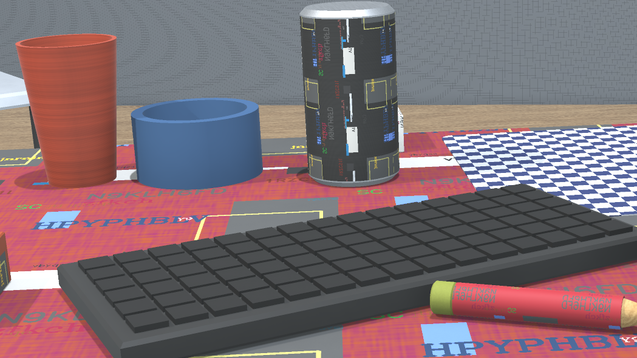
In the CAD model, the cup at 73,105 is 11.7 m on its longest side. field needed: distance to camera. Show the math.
11.7 m can't be right, so I'll go by the picture.
Real size: about 11.7 cm
Opposite edges: (65, 34), (65, 187)
Apparent size = 187 - 34 = 153 px
Focal length: about 1160 px
Distance = focal length * real size / apparent size = 1160 * 11.7 / 153 = 88.7 cm
